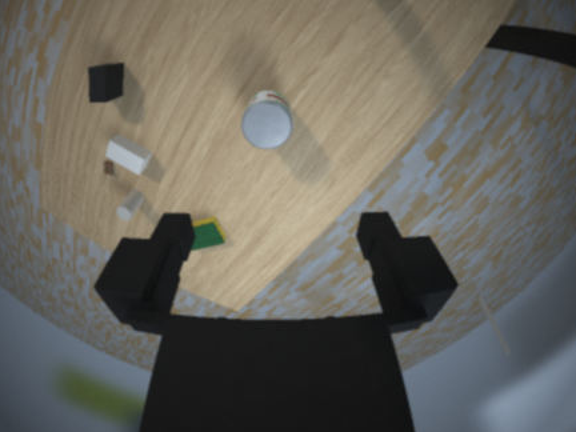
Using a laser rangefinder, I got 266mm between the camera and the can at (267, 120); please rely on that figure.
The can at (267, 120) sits 266mm from the camera.
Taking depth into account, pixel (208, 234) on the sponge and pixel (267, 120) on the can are 255mm apart.
